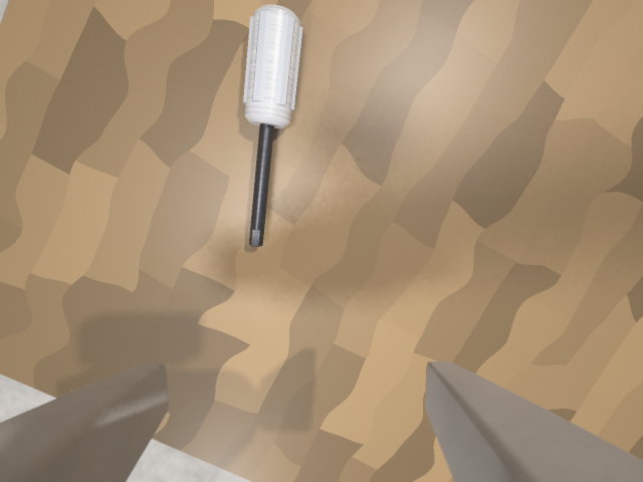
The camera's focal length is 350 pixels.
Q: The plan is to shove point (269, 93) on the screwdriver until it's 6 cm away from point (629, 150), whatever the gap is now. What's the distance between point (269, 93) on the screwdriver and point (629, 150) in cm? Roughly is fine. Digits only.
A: 22
